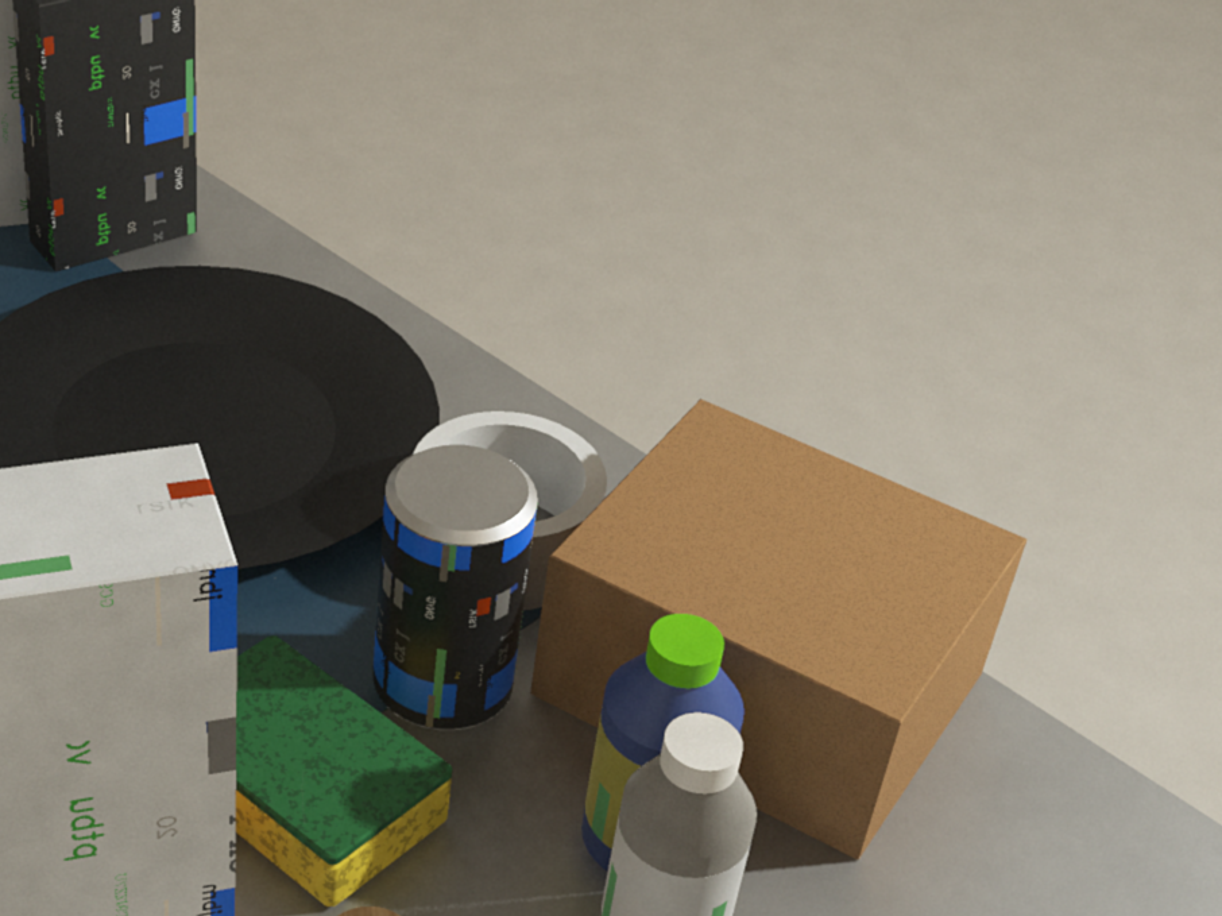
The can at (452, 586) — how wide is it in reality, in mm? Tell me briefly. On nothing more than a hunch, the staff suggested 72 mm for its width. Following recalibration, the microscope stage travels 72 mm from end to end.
64 mm, roughly.
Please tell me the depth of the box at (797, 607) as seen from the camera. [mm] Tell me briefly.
Roughly 910 mm.
